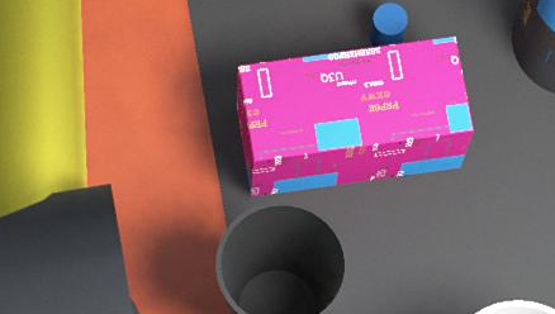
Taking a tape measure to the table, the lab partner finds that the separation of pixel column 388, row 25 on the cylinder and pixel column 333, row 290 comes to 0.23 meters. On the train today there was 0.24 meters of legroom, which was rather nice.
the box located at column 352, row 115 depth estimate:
1.56 meters
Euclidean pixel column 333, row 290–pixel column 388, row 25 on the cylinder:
0.23 meters
